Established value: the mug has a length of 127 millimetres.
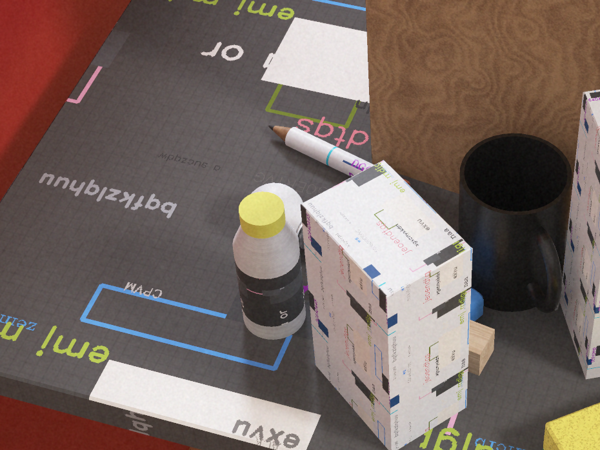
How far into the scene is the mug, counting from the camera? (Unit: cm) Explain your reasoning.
Real size ≈ 12.7 cm (given)
Endpoints: (511, 311), (517, 133)
Size in the image = √((517 - 511)² + (311 - 133)²) = 178 px
Focal length ≈ 1520 px
Depth = focal length · real size / size in the image = 1520 · 12.7 / 178 = 108.4 cm
